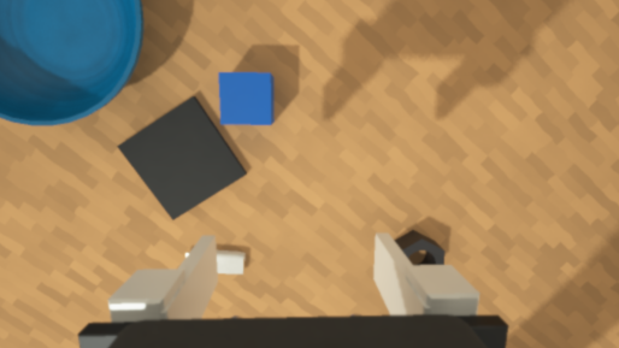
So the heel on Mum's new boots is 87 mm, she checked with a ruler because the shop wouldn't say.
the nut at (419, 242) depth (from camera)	260 mm
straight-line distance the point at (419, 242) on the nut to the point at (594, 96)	182 mm
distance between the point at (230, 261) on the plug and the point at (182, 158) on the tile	94 mm
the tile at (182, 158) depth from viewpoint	250 mm
